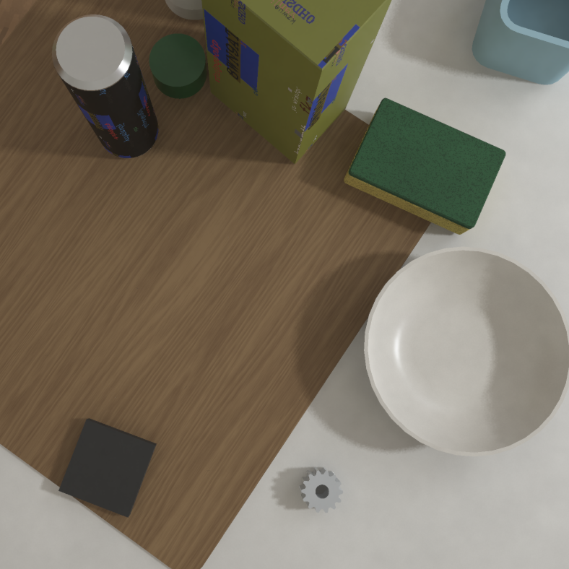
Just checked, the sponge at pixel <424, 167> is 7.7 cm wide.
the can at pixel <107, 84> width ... 5 cm
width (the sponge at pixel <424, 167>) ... 7.7 cm
